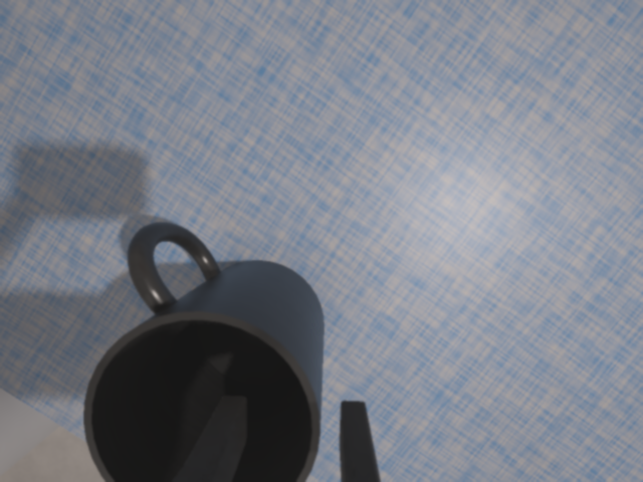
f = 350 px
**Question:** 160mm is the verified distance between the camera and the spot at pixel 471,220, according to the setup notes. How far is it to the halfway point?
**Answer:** 80mm

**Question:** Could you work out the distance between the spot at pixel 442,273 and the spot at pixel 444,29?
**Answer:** 108mm

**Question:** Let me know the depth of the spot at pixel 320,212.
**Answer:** 161mm

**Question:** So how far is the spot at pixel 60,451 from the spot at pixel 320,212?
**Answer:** 936mm

